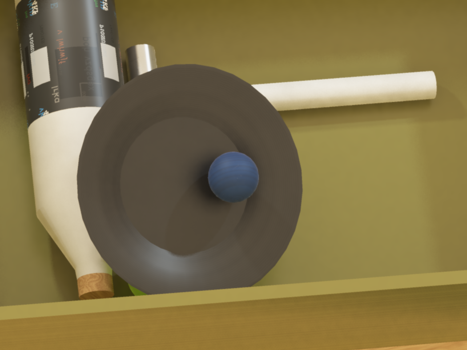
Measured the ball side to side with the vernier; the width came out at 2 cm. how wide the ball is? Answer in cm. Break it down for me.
Physical size ≈ 2.0 cm (your figure)
So the width is 2.0 cm.
